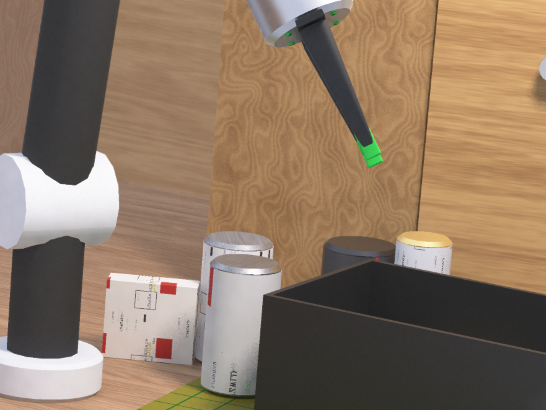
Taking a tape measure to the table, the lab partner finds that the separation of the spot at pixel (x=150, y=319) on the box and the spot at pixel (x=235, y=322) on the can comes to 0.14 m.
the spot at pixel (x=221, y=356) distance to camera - 2.62 m
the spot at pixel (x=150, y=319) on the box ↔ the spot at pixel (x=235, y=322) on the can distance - 0.14 m
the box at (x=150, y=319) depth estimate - 2.73 m
